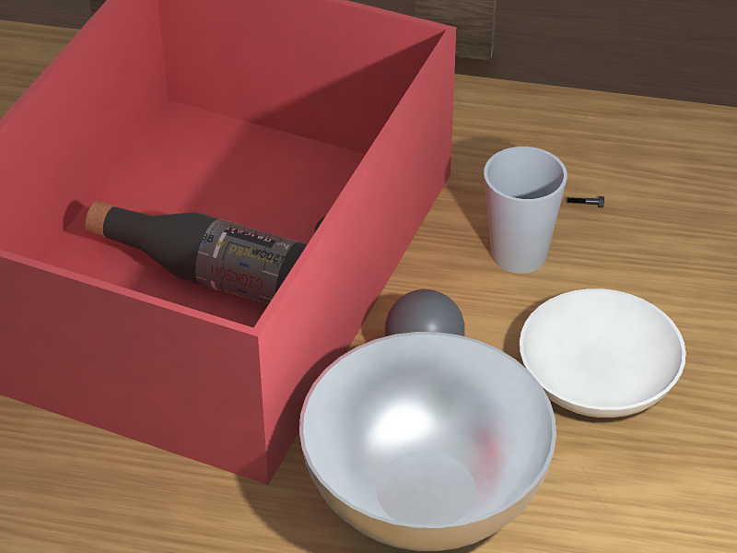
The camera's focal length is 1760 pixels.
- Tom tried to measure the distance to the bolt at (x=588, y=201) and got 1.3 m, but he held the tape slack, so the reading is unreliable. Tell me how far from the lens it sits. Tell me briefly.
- The range from the camera to the bolt at (x=588, y=201) is 1.61 m.
